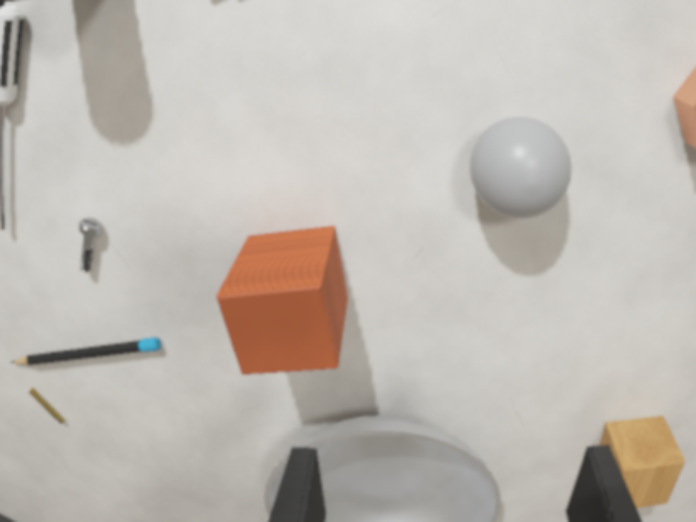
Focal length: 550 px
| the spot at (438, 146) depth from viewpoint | 22.6 centimetres. |
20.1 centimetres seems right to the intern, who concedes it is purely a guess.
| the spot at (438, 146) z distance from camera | 22.6 centimetres. |
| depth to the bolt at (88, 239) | 24.9 centimetres. |
